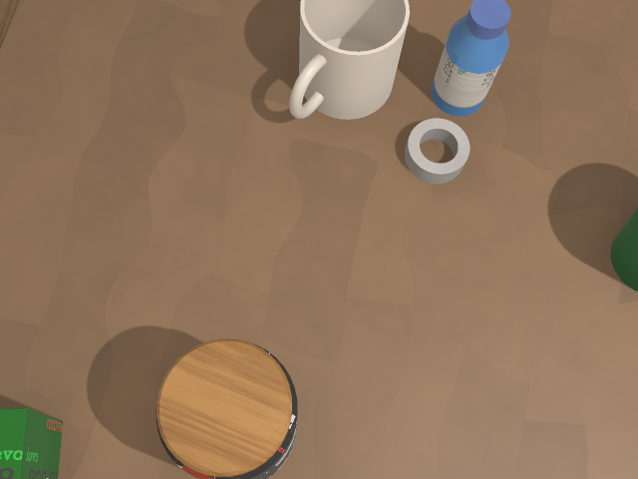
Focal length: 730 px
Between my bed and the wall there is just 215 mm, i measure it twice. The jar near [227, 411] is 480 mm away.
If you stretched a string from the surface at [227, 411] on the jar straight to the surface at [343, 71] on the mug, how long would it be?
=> 319 mm.
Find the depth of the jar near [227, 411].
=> 480 mm.
